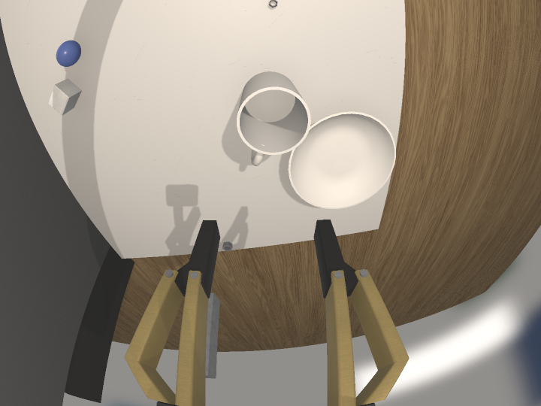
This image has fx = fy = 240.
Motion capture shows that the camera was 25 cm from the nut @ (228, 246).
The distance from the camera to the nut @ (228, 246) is 25 cm.
